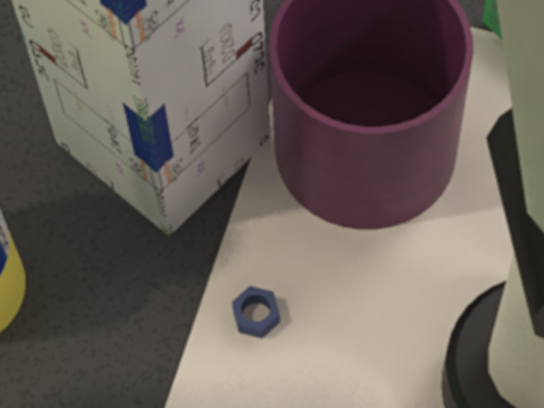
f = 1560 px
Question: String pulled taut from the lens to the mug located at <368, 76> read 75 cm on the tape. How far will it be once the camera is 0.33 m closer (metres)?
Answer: 0.42 m.

